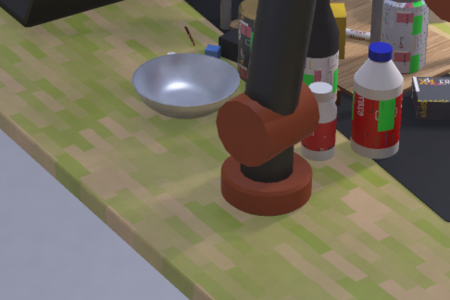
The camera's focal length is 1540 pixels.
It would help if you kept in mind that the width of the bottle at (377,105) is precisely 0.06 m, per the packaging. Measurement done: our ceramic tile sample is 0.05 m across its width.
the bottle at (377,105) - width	0.06 m.
